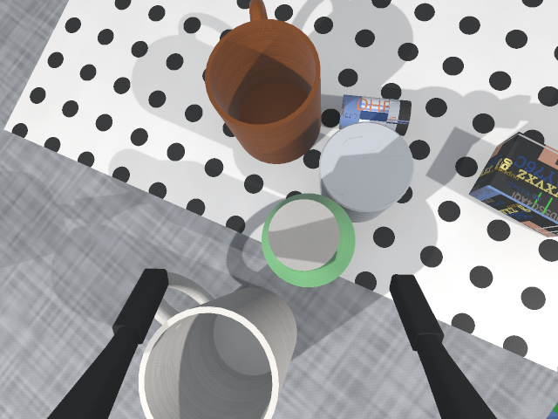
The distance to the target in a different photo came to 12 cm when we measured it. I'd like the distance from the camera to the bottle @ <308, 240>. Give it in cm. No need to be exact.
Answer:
15 cm.
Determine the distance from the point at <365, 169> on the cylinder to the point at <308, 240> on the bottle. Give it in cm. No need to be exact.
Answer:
9 cm.
